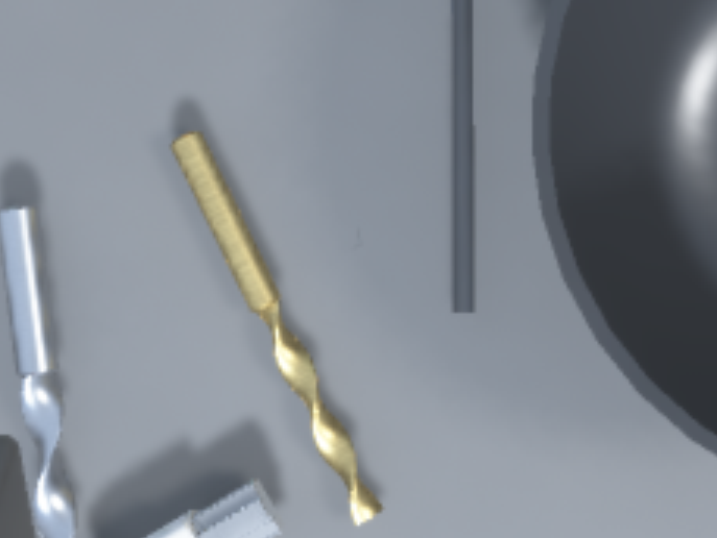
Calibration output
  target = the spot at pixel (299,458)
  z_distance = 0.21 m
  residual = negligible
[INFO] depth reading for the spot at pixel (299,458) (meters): 0.21
